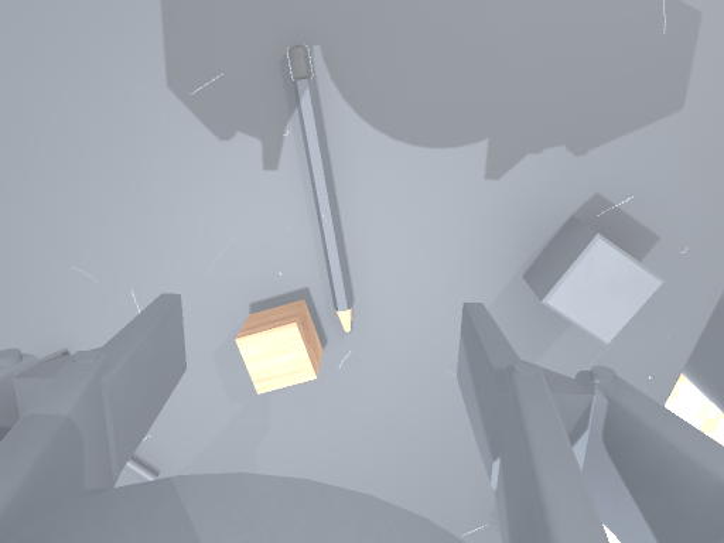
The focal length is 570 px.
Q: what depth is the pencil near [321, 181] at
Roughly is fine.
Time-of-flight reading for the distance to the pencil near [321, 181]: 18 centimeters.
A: 18 centimeters.
